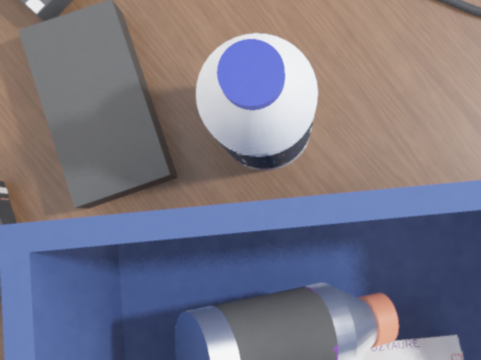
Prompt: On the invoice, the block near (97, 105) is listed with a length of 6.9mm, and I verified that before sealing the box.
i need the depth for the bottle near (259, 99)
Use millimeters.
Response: 332mm

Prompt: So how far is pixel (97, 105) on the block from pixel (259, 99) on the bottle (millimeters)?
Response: 179mm

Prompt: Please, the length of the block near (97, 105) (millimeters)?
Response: It looks closer to 120mm, so I'd double-check that 6.9mm.

